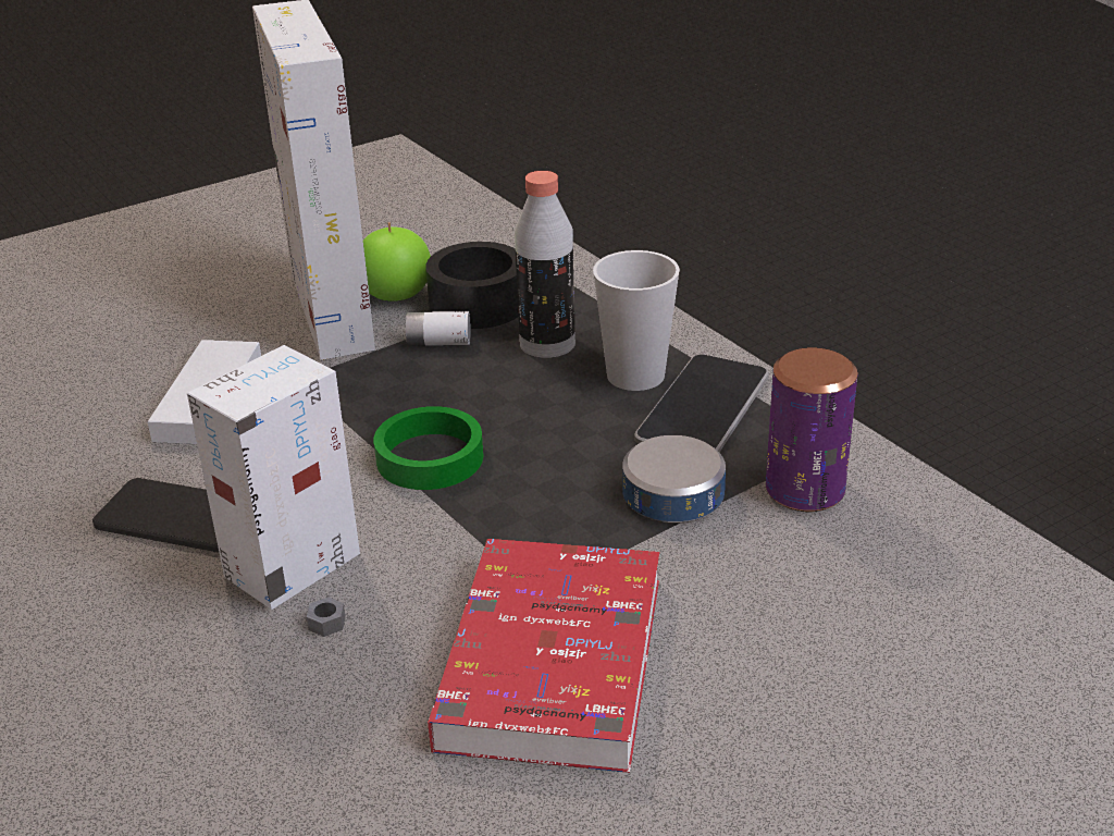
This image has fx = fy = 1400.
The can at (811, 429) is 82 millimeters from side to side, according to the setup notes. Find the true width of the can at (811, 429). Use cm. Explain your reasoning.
True size = 8.2 cm (given)
So the width is 8.2 cm.
